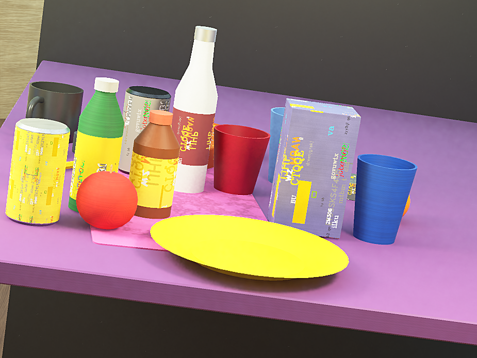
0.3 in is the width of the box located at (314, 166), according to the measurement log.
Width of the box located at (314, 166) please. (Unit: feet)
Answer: It looks closer to 0.3 ft, so I'd double-check that 0.3 in.
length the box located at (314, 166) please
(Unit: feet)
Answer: 0.6 ft
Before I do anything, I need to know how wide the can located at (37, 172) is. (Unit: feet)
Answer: 0.2 ft
